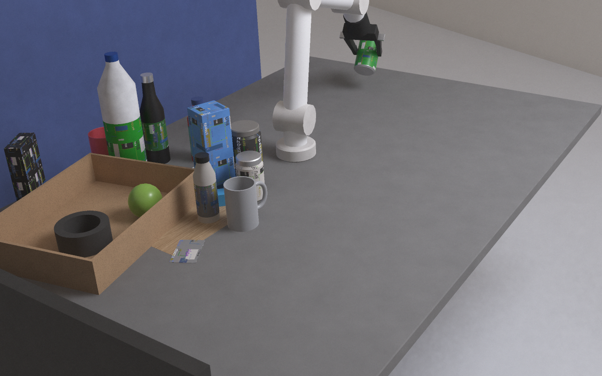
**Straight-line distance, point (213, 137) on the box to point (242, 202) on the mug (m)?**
0.19

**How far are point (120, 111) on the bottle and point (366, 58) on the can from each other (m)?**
0.83

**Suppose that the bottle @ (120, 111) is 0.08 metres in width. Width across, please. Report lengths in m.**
0.08

